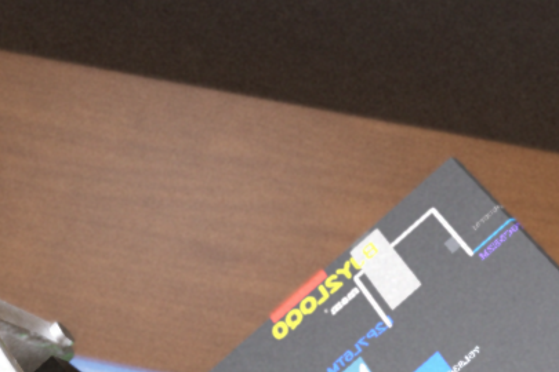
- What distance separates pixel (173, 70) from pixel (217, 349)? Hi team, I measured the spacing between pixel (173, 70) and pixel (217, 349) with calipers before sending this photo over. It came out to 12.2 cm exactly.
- 12.2 cm.
